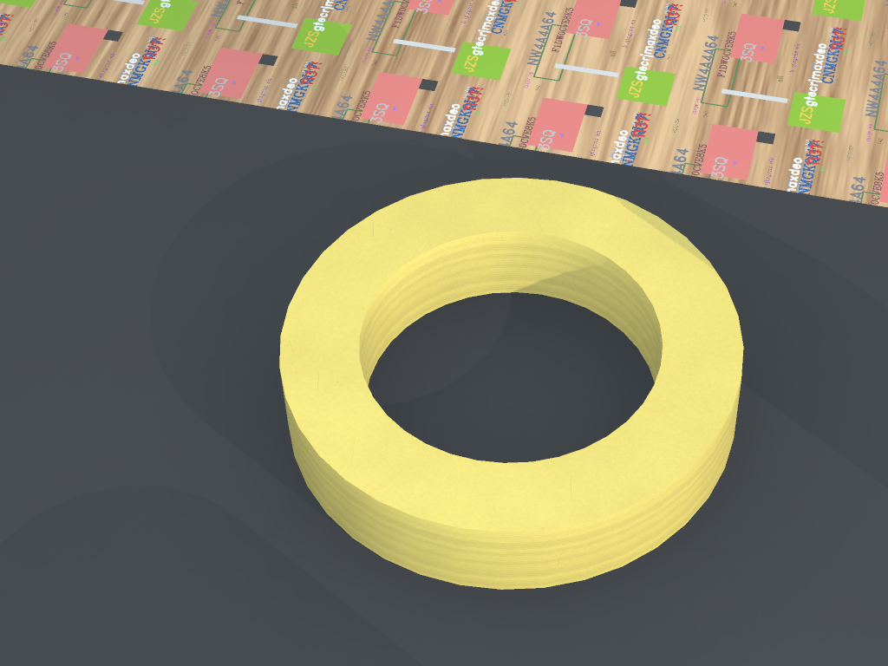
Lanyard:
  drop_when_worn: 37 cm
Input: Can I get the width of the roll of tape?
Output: 11.3 cm
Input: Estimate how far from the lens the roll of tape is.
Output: 45.6 cm
